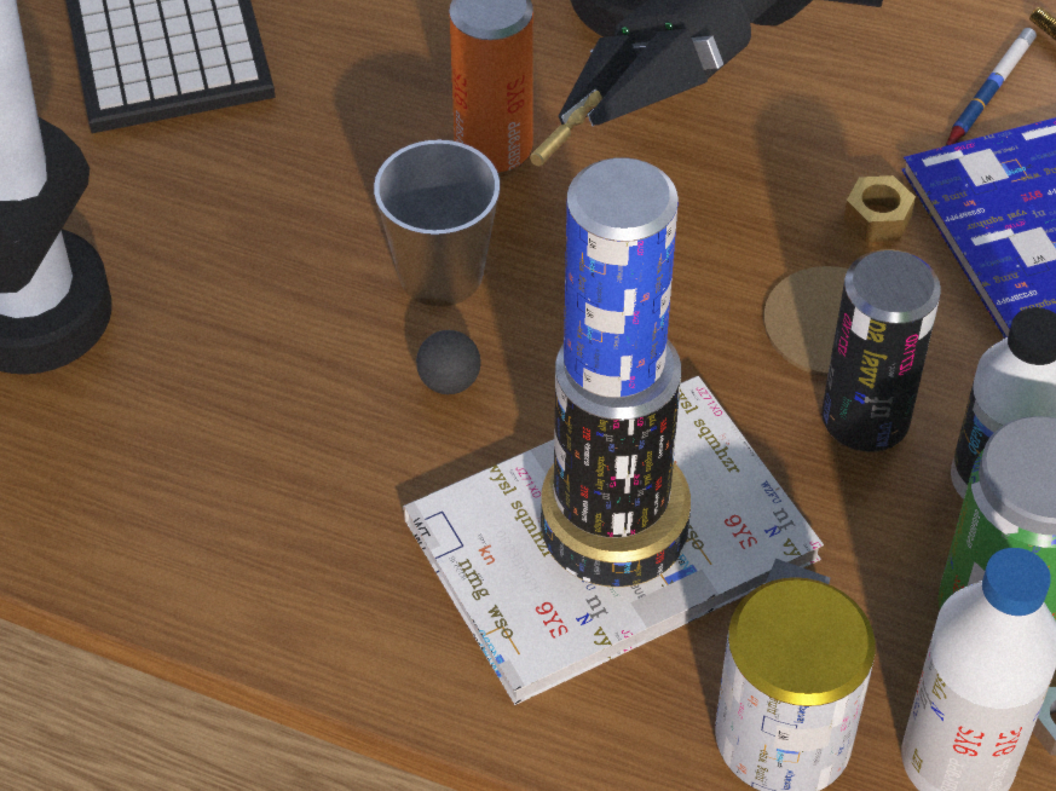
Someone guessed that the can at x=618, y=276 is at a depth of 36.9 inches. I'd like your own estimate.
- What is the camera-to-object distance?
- 41.3 inches
